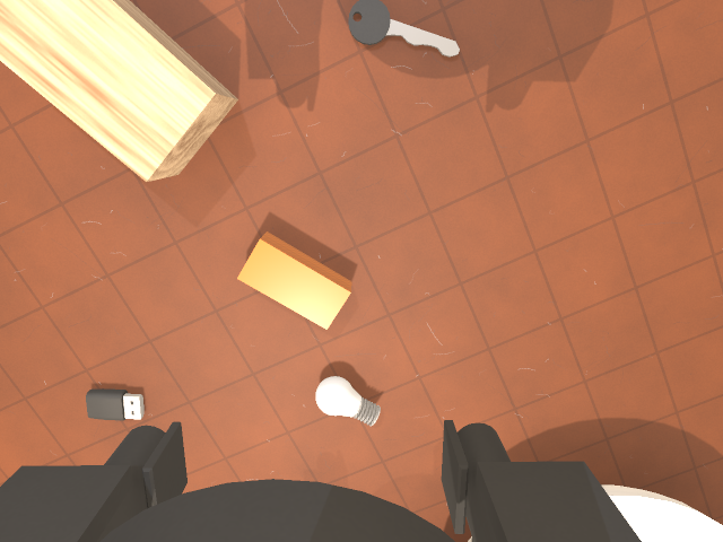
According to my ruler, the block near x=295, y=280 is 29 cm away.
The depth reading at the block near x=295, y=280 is 29 cm.
